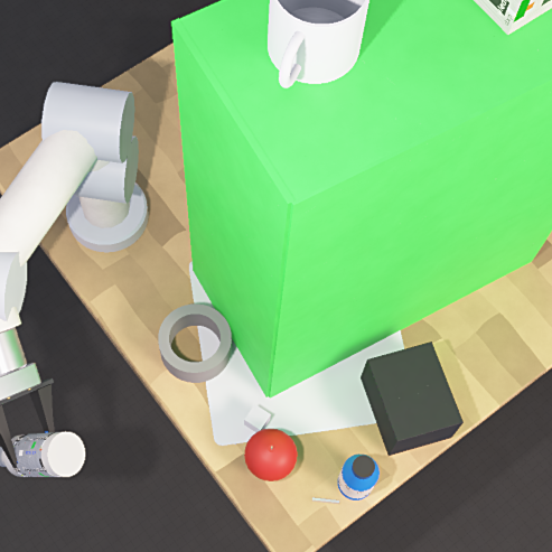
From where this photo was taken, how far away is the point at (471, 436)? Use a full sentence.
The z-distance from the camera to the point at (471, 436) is 2158 millimeters.
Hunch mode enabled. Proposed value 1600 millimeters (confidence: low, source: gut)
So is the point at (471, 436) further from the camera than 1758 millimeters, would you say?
Yes
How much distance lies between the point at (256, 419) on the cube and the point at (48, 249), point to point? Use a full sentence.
As the crow flies, the point at (256, 419) on the cube to the point at (48, 249) is 434 millimeters.
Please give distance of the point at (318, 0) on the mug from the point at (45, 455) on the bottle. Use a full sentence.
The distance from the point at (318, 0) on the mug to the point at (45, 455) on the bottle is 650 millimeters.
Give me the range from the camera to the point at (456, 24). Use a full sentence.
The camera is separated from the point at (456, 24) by 1019 millimeters.
